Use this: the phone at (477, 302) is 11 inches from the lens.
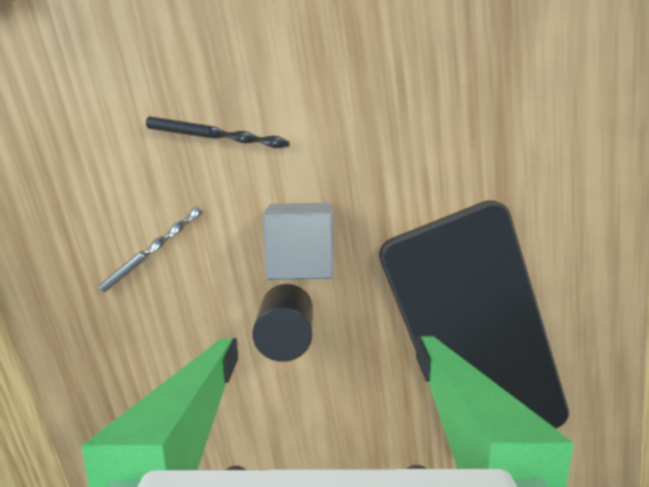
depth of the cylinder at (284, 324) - 9.7 inches
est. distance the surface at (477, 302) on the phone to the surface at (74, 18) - 12 inches
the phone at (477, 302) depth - 11 inches
